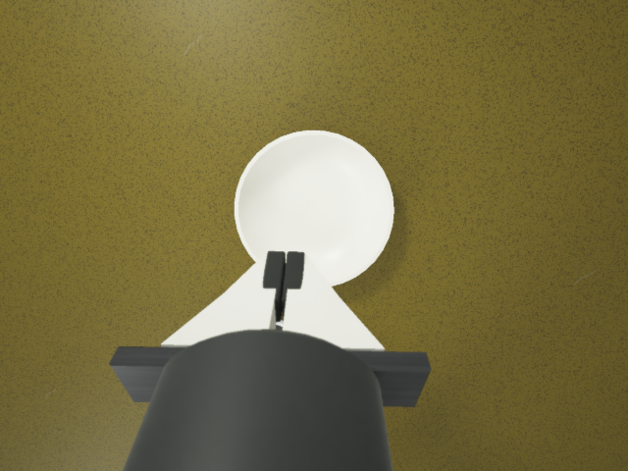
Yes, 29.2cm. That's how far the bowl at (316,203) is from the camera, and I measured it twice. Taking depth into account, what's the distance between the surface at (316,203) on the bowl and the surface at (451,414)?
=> 26.4cm
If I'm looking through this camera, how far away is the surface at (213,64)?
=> 27.2cm
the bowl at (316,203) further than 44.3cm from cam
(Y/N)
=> N
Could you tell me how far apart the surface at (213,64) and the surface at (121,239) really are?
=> 18.4cm
